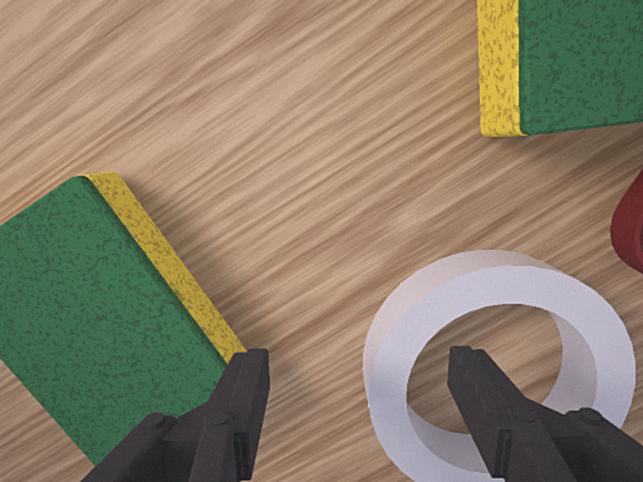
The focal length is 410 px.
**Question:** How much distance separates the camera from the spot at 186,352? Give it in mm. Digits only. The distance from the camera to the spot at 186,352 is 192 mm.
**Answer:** 192

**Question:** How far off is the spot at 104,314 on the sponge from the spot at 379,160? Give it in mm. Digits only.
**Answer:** 149

